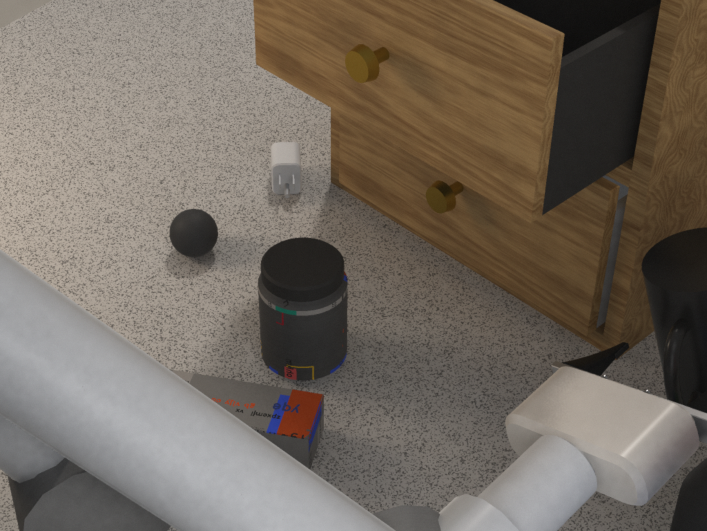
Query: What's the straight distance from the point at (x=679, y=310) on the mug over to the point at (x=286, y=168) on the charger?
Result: 47.3 centimeters
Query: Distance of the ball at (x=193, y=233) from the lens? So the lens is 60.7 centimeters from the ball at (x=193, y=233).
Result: 60.7 centimeters
